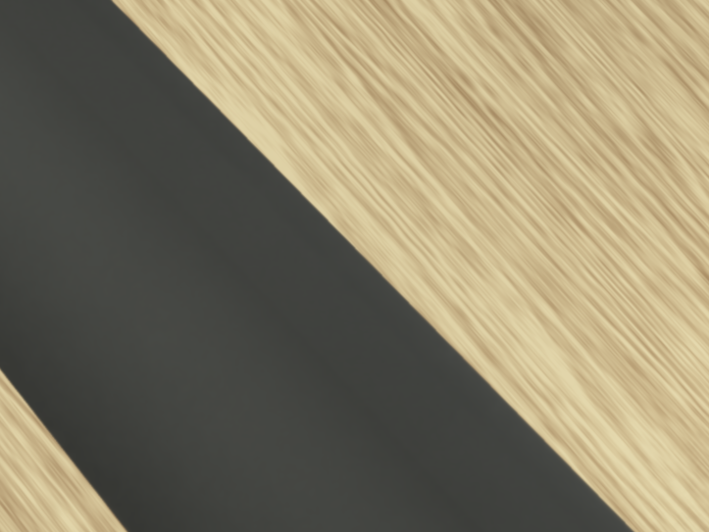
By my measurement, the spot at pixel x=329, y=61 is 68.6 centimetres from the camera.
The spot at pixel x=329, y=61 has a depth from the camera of 68.6 centimetres.
